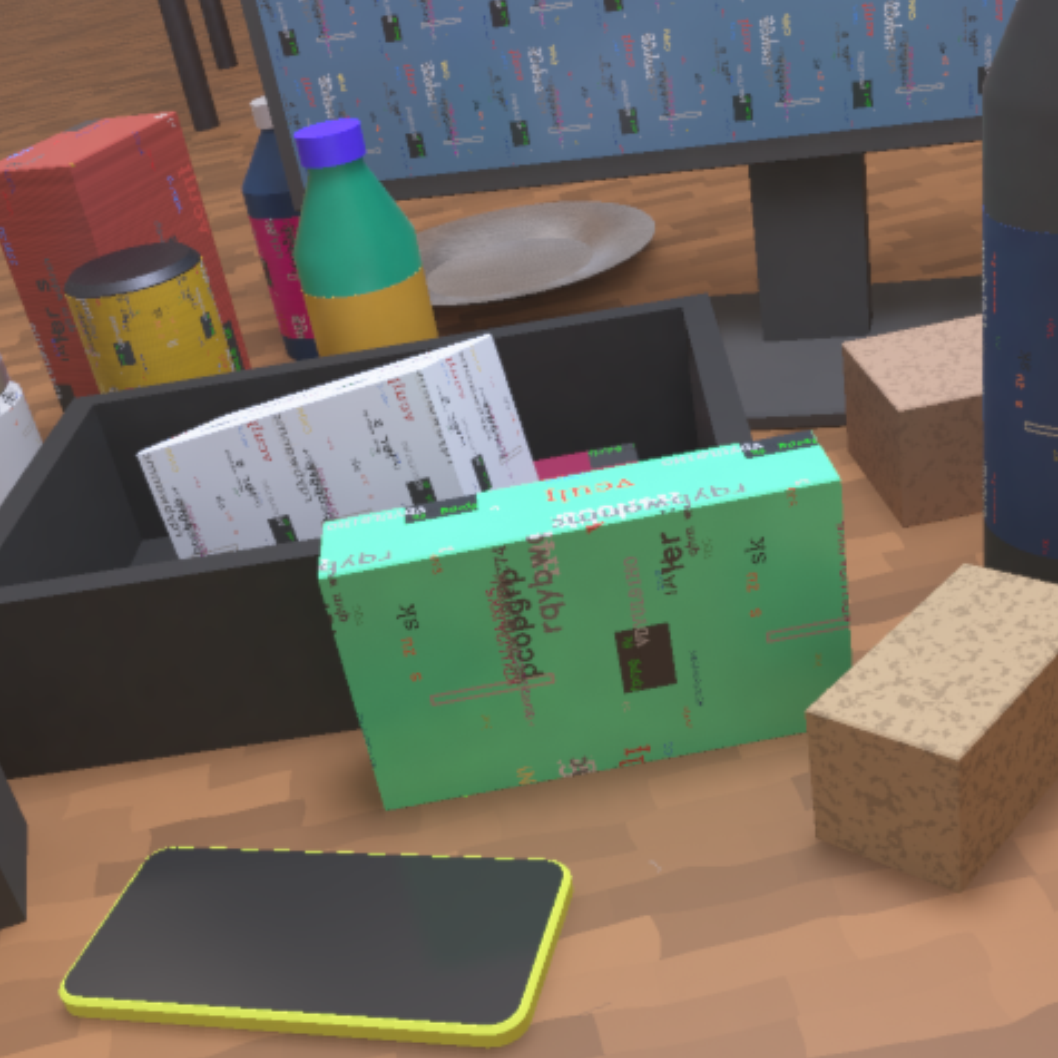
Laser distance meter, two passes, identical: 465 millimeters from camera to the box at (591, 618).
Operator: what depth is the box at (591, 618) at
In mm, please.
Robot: 465mm
